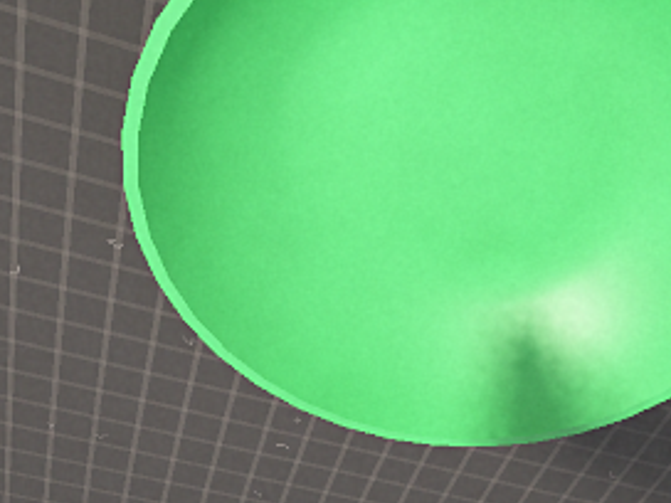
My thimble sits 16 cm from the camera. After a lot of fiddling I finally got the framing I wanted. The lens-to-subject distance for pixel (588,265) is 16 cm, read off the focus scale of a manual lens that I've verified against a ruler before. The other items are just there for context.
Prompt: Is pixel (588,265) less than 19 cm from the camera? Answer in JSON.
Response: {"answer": true}

